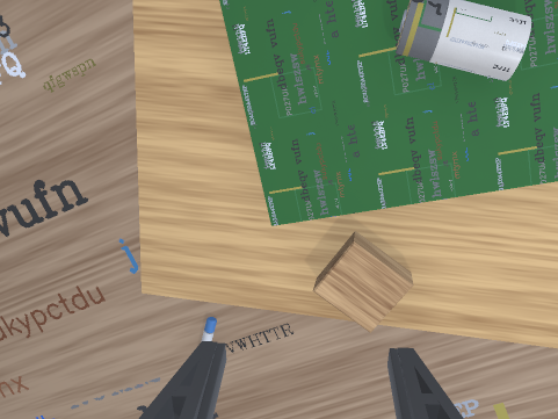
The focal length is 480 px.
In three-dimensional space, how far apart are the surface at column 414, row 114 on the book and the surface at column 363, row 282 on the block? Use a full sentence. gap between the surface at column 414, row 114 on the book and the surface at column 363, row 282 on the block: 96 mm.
The 3D distance between the surface at column 414, row 114 on the book and the surface at column 363, row 282 on the block comes to 96 mm.
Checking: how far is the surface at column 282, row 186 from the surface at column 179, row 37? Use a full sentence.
The distance from the surface at column 282, row 186 to the surface at column 179, row 37 is 101 mm.
